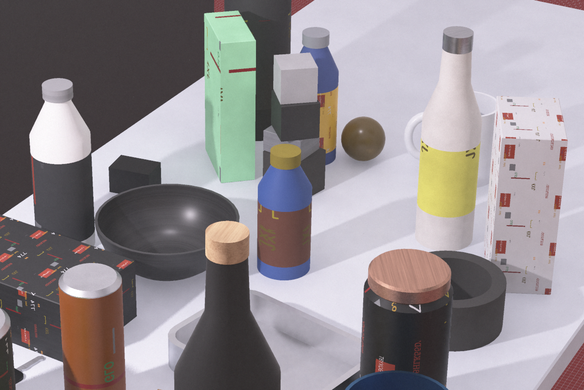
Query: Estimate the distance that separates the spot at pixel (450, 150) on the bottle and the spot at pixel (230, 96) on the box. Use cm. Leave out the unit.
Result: 26
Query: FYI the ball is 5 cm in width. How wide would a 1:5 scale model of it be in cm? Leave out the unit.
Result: 1
